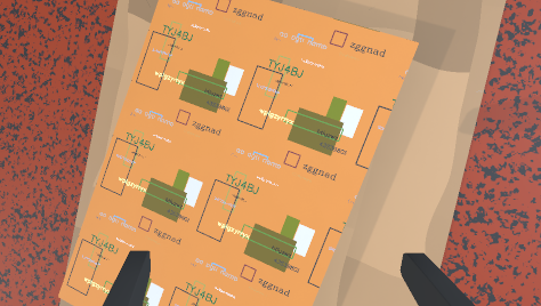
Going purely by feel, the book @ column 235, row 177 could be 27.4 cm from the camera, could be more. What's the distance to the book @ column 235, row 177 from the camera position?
It's roughly 22.5 cm from the lens.
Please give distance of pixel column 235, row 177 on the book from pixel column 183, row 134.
Looks like 3.9 cm.
